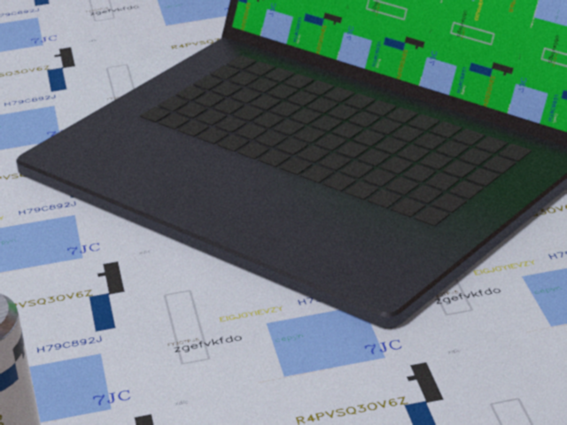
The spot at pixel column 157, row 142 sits 1181 mm from the camera.
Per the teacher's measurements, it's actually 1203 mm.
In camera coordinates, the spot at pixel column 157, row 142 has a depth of 1203 mm.
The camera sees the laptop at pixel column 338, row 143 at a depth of 1179 mm.
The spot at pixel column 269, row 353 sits 1002 mm from the camera.
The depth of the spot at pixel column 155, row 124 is 1225 mm.
